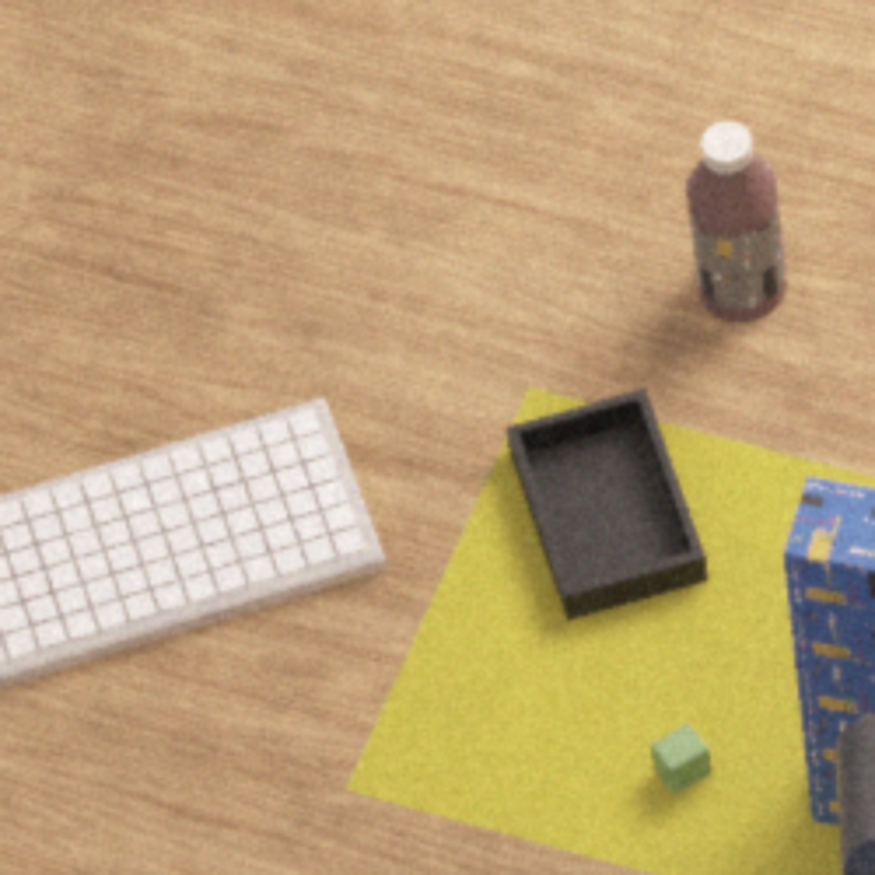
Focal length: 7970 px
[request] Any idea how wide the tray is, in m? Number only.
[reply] 0.09
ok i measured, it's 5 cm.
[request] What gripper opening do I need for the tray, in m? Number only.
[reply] 0.05
